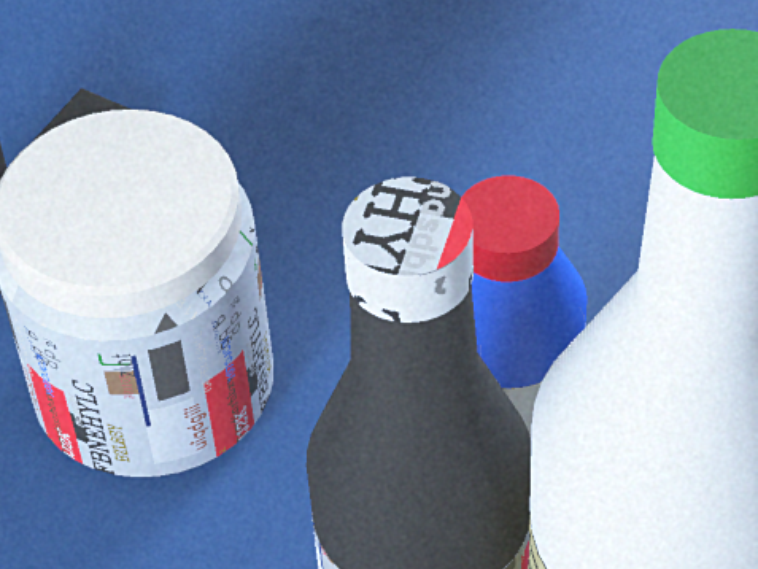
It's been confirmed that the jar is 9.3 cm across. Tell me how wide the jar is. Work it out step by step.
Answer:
Real size = 9.3 cm, as given
No estimate is needed, so the answer is 9.3 cm.
